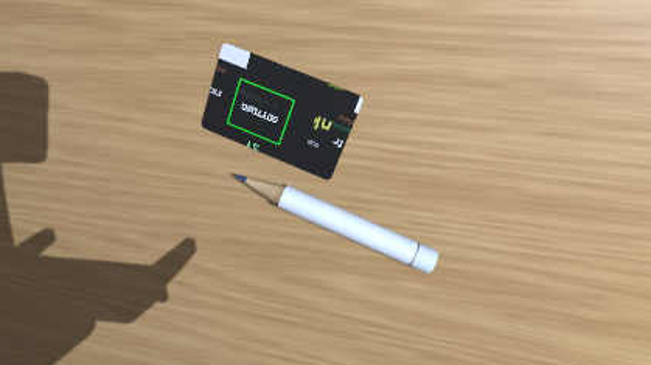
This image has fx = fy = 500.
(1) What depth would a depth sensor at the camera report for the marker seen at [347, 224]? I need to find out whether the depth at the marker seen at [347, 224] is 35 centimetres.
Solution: 29.2 centimetres
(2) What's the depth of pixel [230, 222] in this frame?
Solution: 32.3 centimetres
